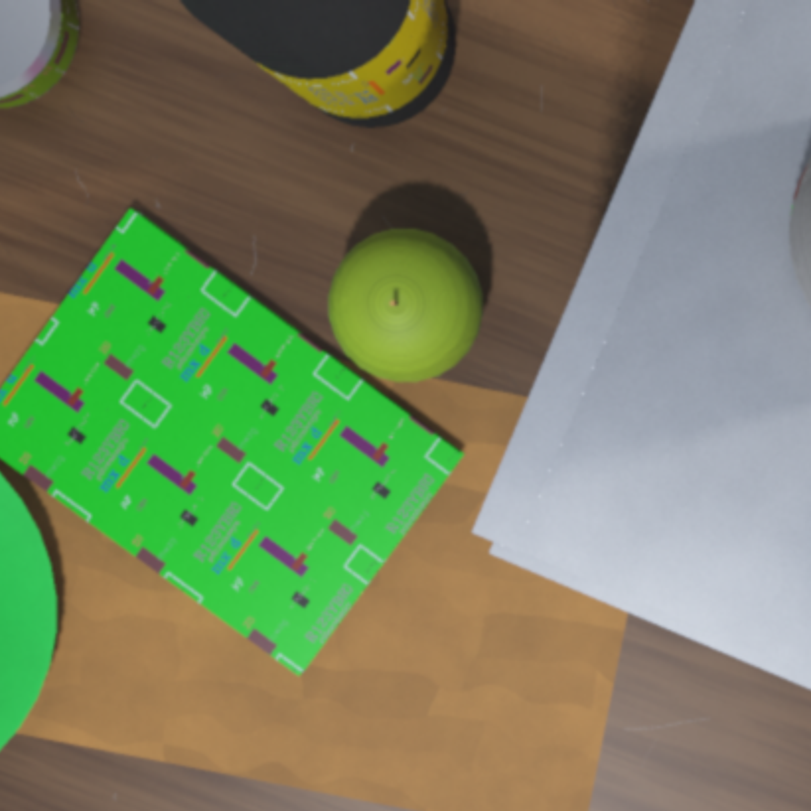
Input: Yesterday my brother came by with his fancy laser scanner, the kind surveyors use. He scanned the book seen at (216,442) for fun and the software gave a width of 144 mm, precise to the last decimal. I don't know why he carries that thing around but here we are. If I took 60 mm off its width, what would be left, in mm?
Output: 84 mm
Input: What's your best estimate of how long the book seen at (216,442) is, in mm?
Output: 210 mm
